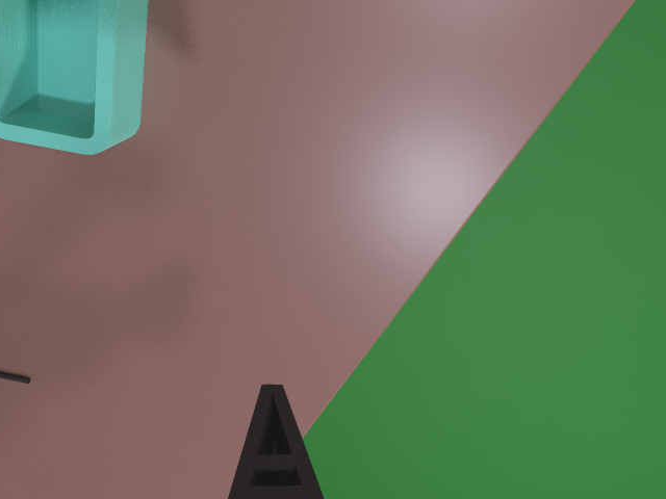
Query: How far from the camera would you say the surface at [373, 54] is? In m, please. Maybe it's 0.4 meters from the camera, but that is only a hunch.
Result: About 0.287 meters.
